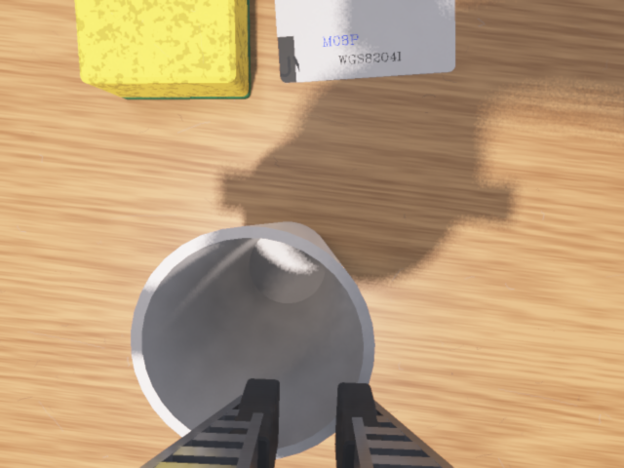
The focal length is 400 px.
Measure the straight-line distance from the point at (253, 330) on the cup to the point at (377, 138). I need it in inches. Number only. 4.4
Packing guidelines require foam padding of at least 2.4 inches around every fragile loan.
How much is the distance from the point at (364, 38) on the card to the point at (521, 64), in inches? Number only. 3.1
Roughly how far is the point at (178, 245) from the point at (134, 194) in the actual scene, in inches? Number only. 1.4
